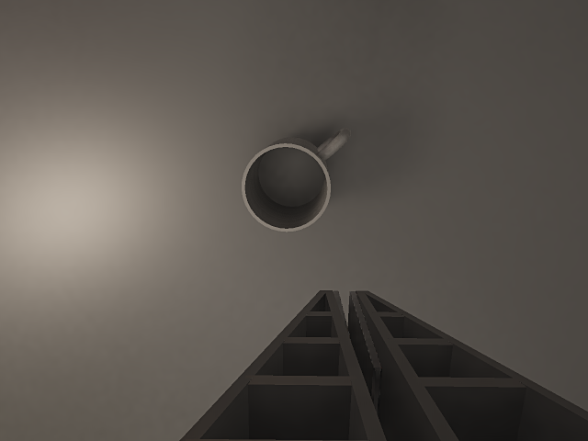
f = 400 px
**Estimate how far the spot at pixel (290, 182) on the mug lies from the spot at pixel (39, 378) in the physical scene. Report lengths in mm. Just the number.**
430

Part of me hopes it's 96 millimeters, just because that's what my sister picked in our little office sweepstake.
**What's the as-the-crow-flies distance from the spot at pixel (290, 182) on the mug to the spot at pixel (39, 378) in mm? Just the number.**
430

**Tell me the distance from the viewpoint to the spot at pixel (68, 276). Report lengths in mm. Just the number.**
489

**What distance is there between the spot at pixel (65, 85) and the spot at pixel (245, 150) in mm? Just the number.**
205

